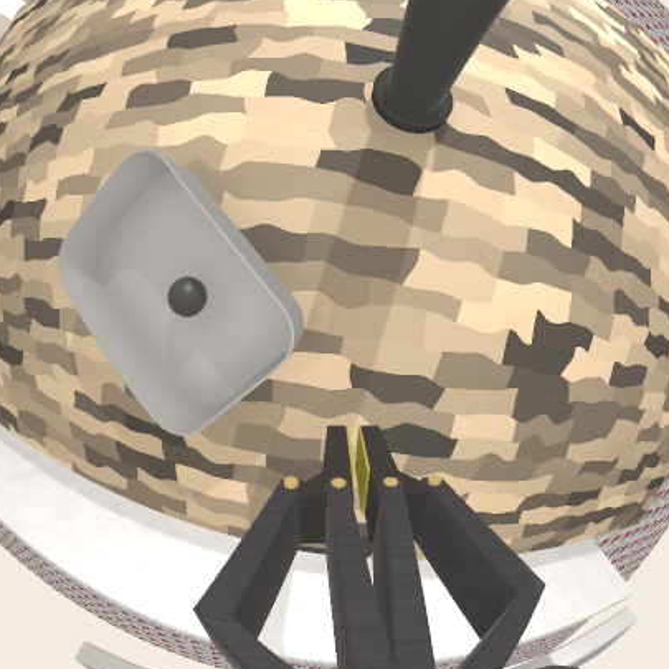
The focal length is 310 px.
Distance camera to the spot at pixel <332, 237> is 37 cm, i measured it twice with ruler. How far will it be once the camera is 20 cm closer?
17 cm

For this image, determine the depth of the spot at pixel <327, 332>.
Approximately 39.3 cm

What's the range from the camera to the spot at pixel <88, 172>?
Approximately 34.7 cm

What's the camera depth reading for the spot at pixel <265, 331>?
Approximately 39 cm

